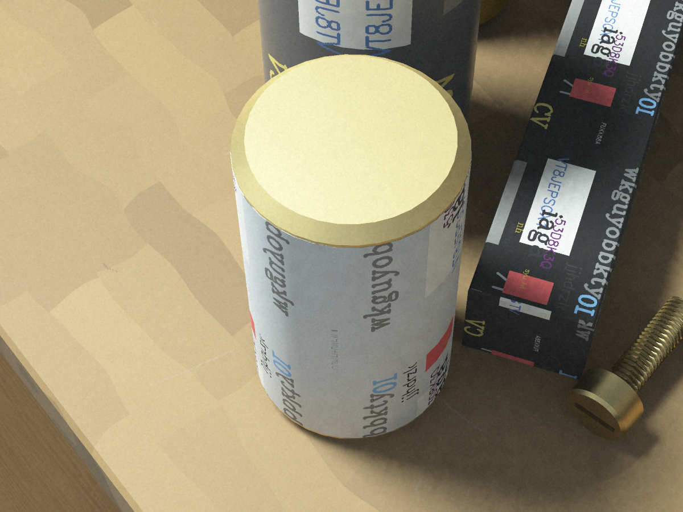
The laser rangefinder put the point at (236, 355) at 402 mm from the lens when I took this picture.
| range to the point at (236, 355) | 402 mm |
